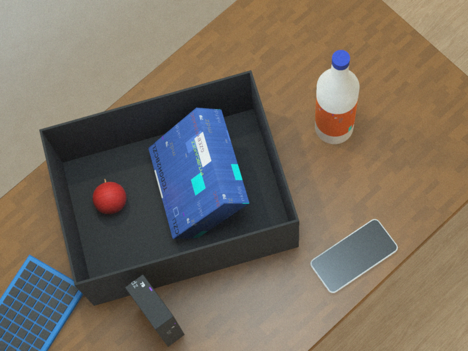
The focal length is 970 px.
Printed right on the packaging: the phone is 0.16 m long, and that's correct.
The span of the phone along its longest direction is 0.16 m.
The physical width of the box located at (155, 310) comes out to 0.04 m.
